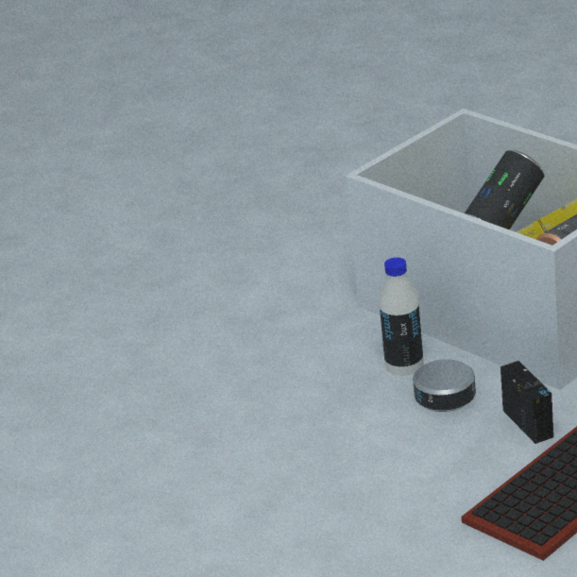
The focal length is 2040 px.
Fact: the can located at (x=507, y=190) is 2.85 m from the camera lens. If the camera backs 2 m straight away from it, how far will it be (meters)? 4.85 m
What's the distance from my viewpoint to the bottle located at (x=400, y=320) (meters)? ~2.81 m
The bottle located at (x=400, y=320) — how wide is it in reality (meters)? ~0.05 m
